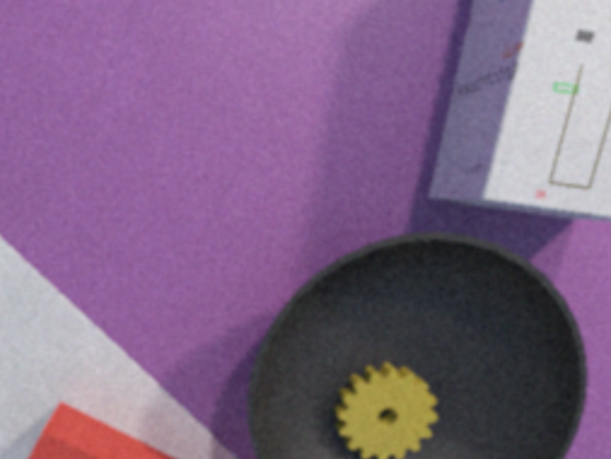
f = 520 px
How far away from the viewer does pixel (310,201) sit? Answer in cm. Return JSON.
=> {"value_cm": 25.2}
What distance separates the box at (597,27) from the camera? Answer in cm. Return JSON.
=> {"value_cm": 22.3}
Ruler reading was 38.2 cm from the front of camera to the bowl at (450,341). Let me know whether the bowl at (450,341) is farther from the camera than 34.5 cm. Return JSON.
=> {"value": true}
